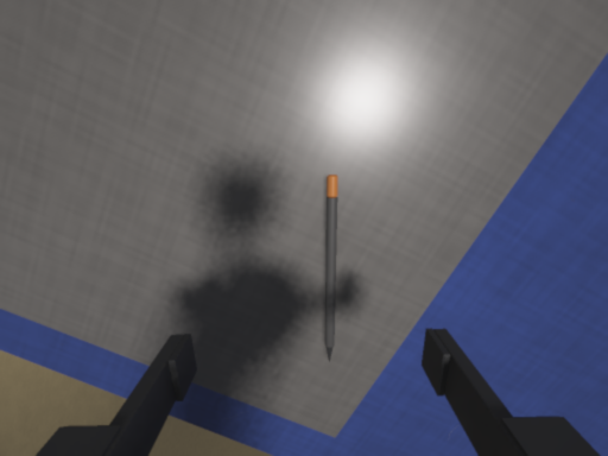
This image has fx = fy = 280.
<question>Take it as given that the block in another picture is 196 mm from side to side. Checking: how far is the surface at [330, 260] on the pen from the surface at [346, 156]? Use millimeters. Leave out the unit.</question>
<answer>69</answer>
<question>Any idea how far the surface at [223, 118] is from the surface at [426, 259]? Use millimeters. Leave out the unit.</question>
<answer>162</answer>
